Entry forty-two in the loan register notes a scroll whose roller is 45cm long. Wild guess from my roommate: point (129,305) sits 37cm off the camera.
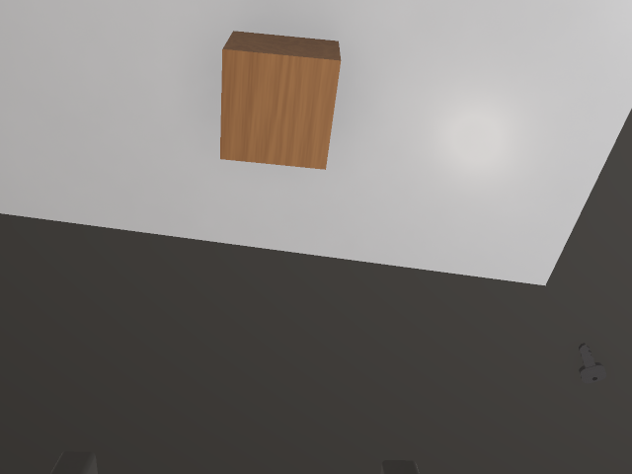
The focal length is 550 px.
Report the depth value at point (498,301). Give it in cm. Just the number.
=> 42.8
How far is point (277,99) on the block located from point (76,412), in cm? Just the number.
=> 37.9
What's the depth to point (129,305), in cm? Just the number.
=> 43.4
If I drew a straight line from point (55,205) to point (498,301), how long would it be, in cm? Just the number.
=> 33.6
